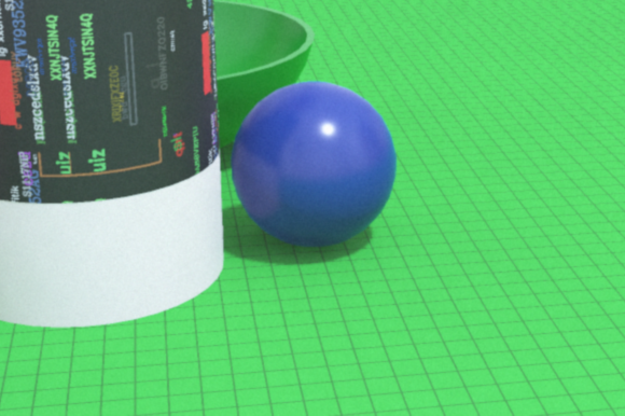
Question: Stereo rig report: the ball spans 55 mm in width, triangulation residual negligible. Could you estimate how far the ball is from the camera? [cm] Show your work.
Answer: Actual size = 5.5 cm (your figure)
Endpoints: (232, 163), (396, 163)
Size in the image = 396 - 232 = 164 px
Focal length: about 1270 px
Depth = focal length * actual size / size in the image = 1270 * 5.5 / 164 = 42.6 cm
